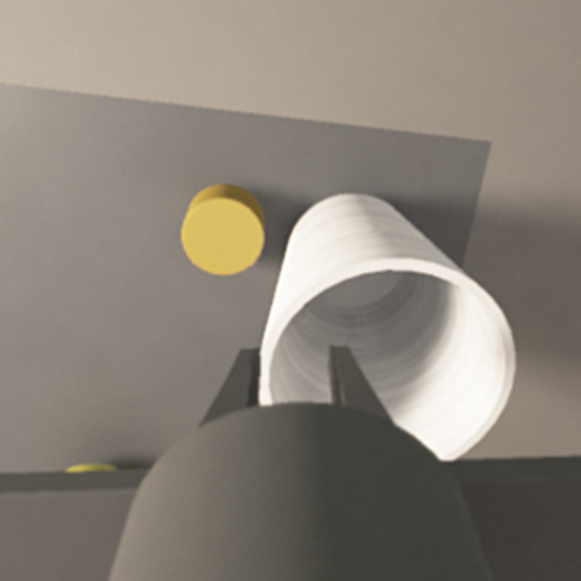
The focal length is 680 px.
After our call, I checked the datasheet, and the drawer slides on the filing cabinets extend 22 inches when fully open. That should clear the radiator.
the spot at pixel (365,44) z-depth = 9.8 inches.
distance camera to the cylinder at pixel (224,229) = 10.1 inches.
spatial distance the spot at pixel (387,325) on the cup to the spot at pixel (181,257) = 3.5 inches.
